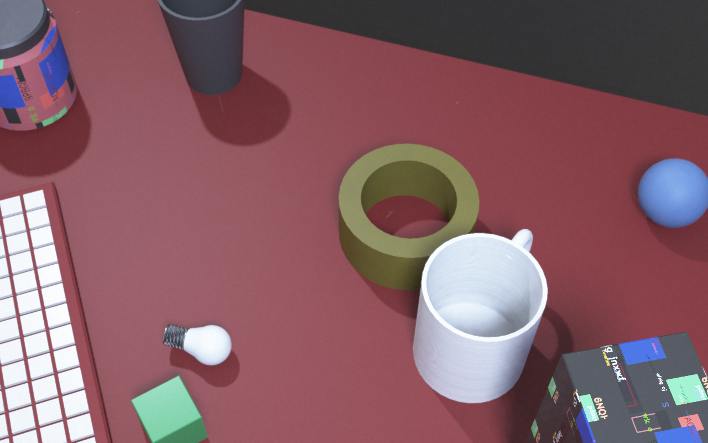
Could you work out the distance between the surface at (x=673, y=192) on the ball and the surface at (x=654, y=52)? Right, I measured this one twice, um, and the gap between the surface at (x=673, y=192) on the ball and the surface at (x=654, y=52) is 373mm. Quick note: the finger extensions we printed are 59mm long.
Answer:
The direct distance between the surface at (x=673, y=192) on the ball and the surface at (x=654, y=52) works out to 373mm.
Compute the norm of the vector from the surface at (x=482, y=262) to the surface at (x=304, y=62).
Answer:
A string stretched from the surface at (x=482, y=262) to the surface at (x=304, y=62) would measure 230mm.
